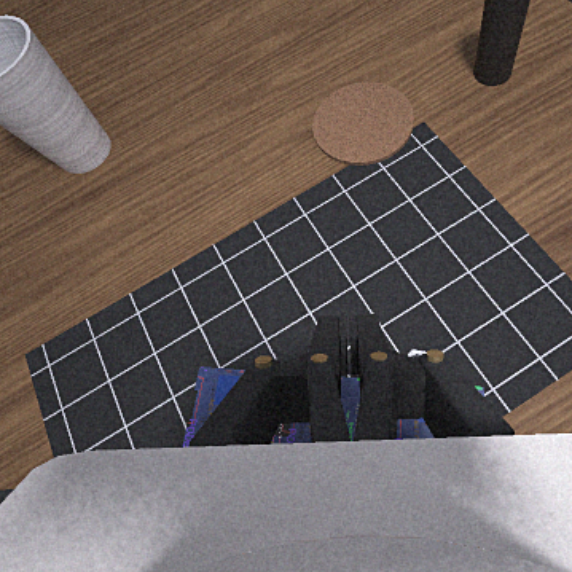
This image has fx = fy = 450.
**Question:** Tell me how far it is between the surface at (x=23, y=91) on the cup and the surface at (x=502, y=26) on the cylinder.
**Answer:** 36.2 centimetres

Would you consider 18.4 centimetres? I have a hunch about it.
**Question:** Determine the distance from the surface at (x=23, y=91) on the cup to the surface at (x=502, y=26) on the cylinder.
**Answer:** 36.2 centimetres

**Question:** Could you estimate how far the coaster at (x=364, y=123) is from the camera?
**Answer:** 38.4 centimetres

